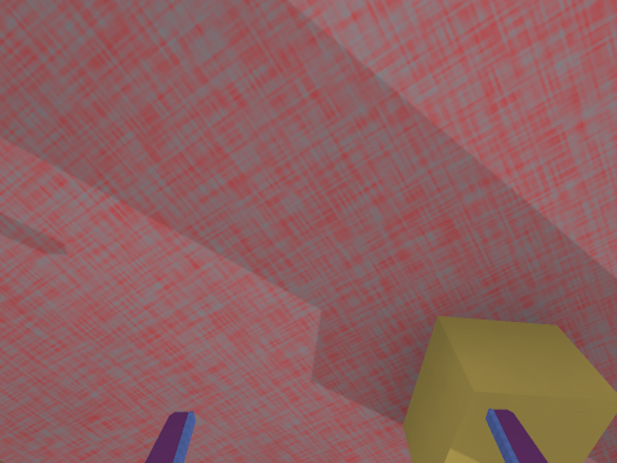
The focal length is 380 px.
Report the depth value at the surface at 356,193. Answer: 15.1 cm
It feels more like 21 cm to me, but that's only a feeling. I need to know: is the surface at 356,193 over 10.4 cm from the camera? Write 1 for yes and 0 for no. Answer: 1
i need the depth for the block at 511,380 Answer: 14.7 cm
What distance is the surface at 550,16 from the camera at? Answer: 12.4 cm
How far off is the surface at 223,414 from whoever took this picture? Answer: 20.8 cm
